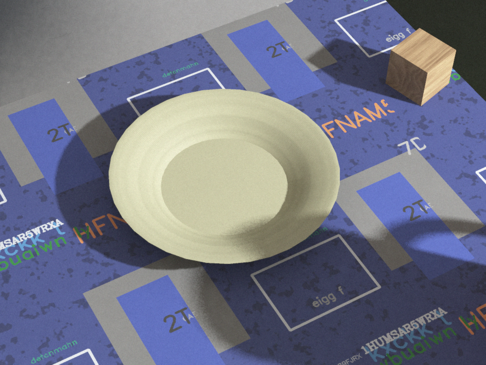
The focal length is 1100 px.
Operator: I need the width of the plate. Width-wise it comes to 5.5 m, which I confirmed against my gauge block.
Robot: About 5.5 inches, going by the photo. Is 5.5 m a typo?
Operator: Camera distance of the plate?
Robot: around 27.1 inches
